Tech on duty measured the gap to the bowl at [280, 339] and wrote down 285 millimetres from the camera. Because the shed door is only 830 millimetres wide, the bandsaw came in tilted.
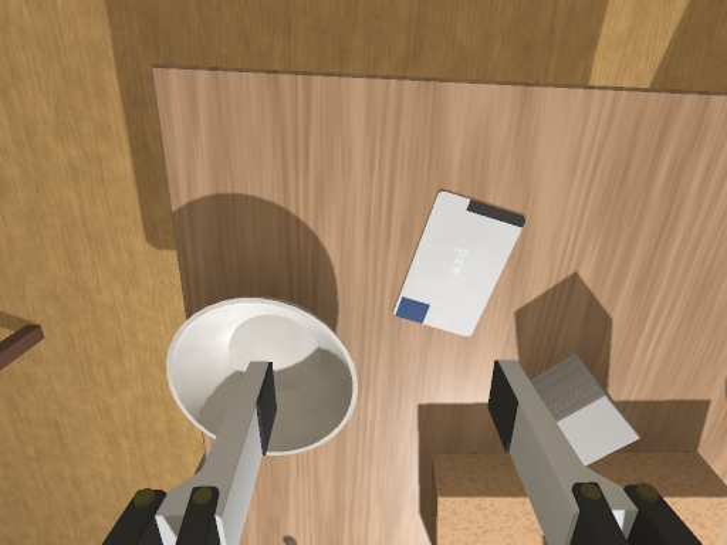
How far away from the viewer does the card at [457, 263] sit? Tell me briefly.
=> Depth: 260 millimetres.
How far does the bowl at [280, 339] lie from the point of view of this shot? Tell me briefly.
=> It's 285 millimetres, as stated.
